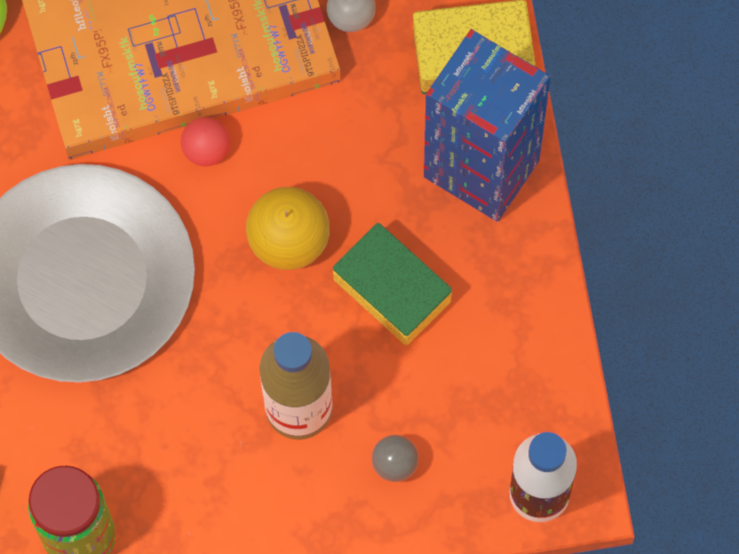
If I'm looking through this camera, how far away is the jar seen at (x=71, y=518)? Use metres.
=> The jar seen at (x=71, y=518) is at a depth of 2.45 m.
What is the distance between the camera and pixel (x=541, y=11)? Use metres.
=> The camera sees pixel (x=541, y=11) at a depth of 3.64 m.
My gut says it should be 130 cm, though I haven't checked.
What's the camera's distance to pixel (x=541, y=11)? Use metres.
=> The range from the camera to pixel (x=541, y=11) is 3.64 m.
